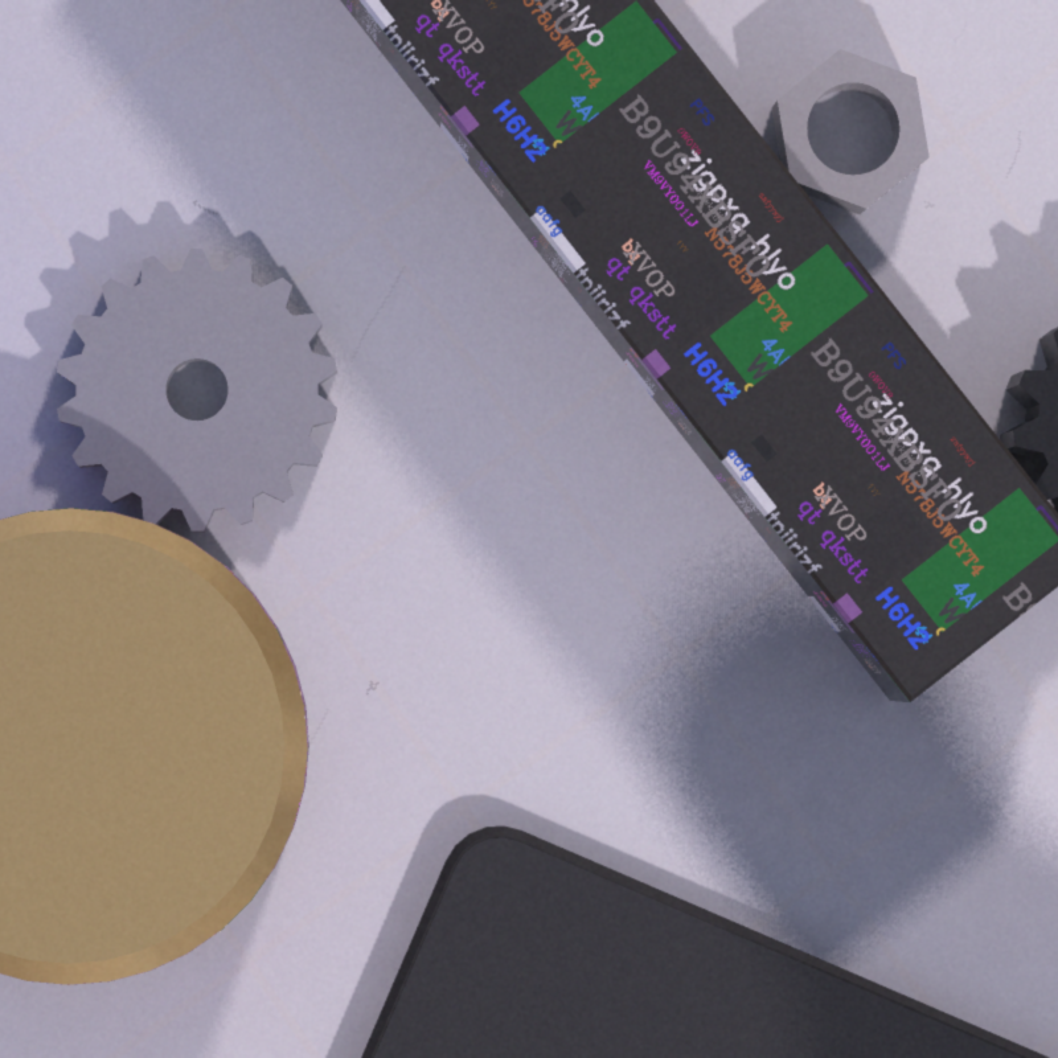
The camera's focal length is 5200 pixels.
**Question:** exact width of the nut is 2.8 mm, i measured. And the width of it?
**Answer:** Roughly 2.8 cm. The 2.8 mm figure must have the wrong number or unit.

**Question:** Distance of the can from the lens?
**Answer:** I'd say 92.5 cm.

